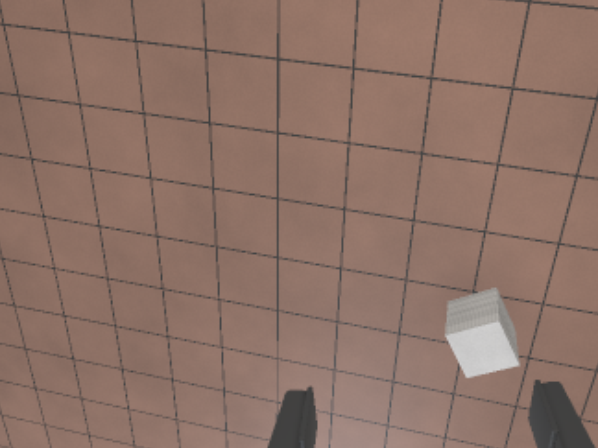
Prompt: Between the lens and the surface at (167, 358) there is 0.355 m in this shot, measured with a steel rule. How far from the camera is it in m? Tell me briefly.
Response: Seen from the camera, the surface at (167, 358) lies at a depth of 0.355 m.

